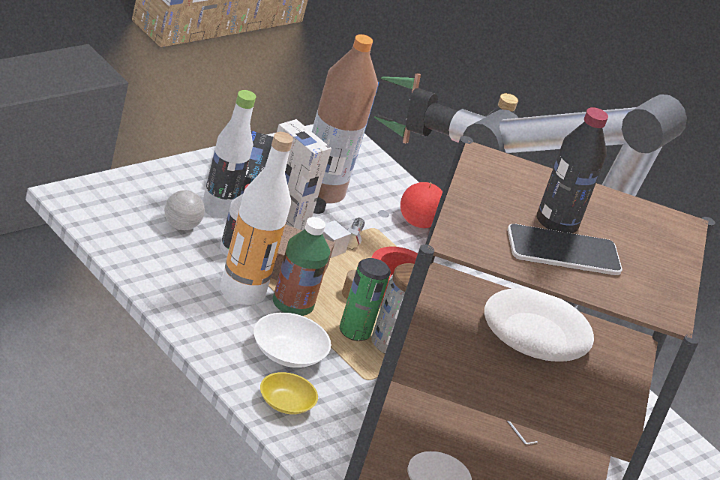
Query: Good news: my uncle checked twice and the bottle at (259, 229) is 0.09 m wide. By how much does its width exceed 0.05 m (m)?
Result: That would be 0.04 m.
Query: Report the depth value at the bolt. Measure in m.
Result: 4.01 m.
